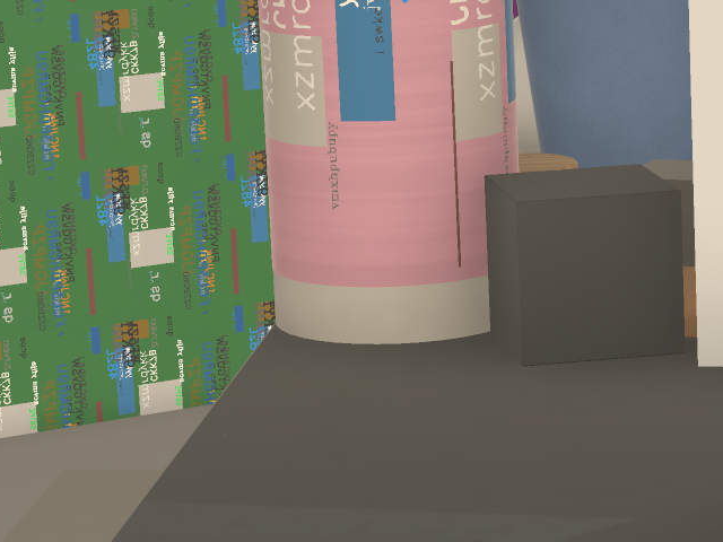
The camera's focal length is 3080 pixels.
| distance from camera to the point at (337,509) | 64.3 centimeters |
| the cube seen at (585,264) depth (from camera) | 75.7 centimeters |
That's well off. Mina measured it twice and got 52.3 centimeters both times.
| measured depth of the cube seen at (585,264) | 52.3 centimeters |
